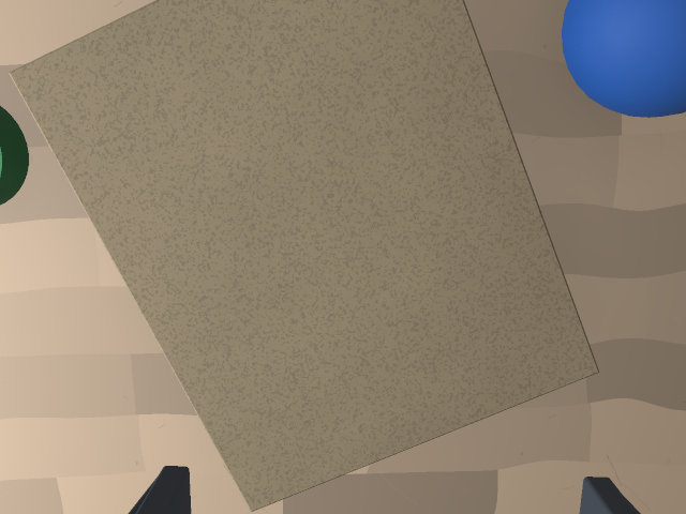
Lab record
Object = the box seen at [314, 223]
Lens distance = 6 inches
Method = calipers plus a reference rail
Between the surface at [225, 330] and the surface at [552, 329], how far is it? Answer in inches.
~3.9 inches

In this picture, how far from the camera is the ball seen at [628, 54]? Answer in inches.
~5.4 inches

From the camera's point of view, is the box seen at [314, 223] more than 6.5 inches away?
No

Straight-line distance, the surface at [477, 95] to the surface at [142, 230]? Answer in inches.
~4 inches

